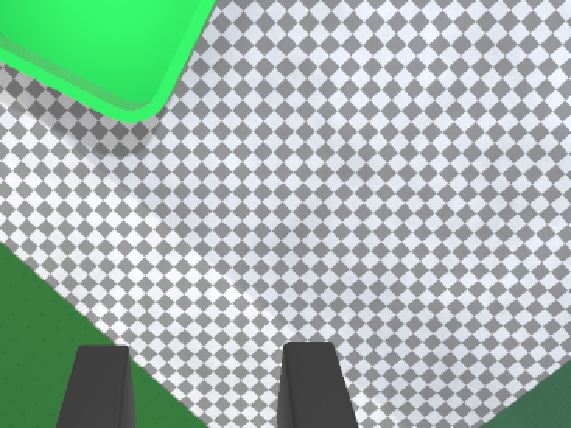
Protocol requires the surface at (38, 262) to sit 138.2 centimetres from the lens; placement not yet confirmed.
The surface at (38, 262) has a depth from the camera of 41.4 centimetres.
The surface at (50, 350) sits 129.6 centimetres from the camera.
